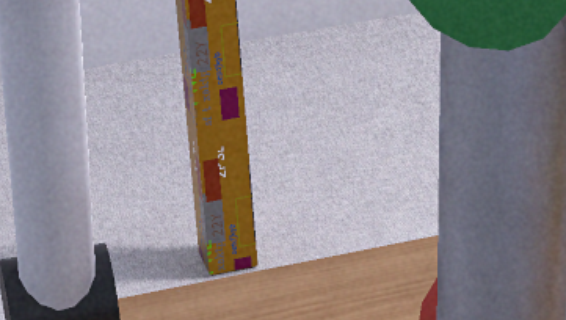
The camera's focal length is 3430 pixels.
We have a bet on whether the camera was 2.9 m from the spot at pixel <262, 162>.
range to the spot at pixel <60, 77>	2.12 m
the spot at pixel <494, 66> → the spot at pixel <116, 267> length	2.55 m
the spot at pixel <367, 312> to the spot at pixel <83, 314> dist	0.27 m
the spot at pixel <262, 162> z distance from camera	4.5 m
